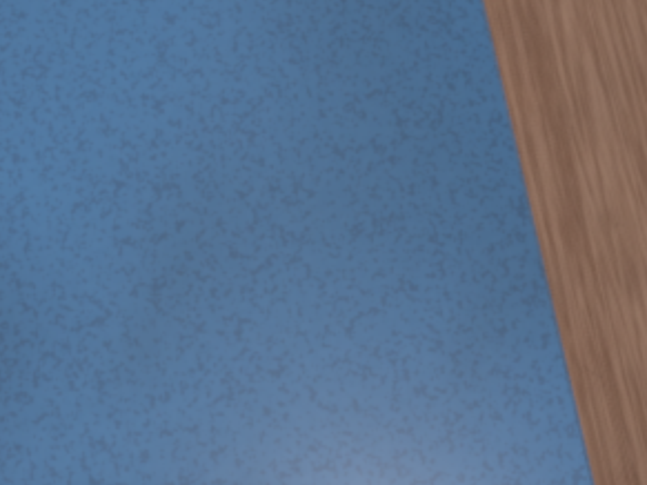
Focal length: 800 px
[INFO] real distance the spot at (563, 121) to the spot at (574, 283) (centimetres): 10.9
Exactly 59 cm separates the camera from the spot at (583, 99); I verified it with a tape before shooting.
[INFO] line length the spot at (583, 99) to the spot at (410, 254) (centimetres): 39.3
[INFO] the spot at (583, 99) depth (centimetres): 59
